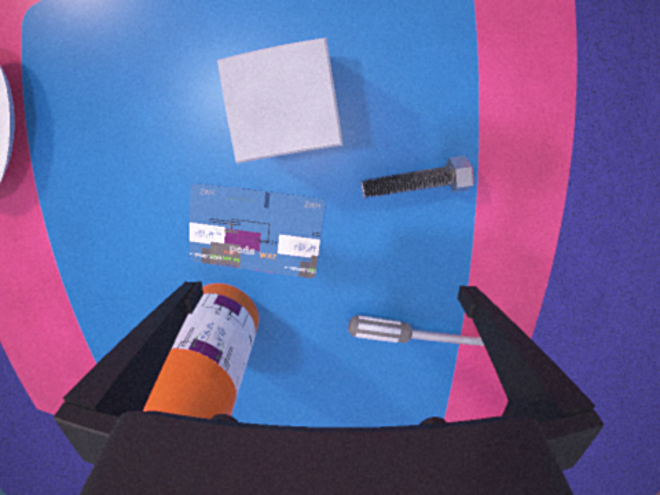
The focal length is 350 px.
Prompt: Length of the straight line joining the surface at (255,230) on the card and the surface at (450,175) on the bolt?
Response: 123 millimeters

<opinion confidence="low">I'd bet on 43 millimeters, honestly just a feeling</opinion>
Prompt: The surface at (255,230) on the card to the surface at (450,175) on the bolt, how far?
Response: 123 millimeters

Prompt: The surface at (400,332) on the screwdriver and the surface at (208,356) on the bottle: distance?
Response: 128 millimeters

